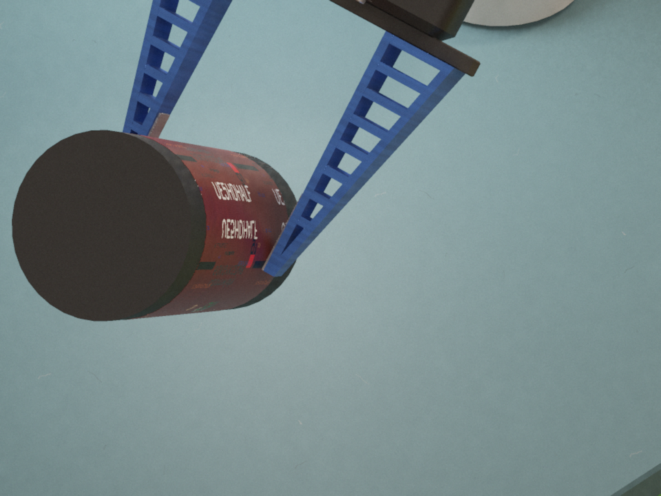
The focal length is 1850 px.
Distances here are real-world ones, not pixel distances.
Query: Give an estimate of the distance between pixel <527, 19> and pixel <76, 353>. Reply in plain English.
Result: As the crow flies, pixel <527, 19> to pixel <76, 353> is 355 millimetres.
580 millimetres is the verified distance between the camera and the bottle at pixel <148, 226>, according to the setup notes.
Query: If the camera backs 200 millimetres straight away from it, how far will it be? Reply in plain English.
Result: That would be 780 millimetres.
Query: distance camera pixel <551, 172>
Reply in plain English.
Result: Pixel <551, 172> is at a depth of 1061 millimetres.
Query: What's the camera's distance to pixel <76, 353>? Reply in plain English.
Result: In camera coordinates, pixel <76, 353> has a depth of 982 millimetres.
